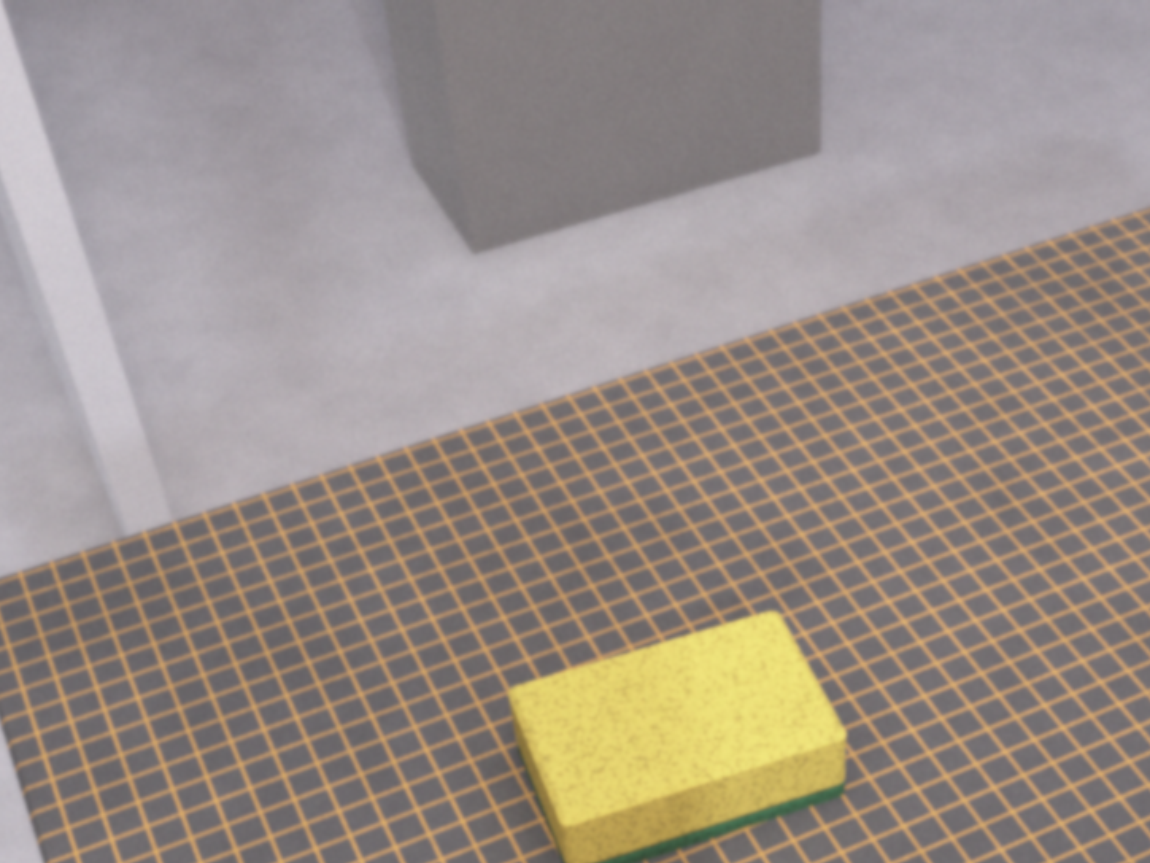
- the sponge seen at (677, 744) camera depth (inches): 23.2
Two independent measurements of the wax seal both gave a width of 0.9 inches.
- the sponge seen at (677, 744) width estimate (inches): 2.6
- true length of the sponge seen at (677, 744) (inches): 3.7
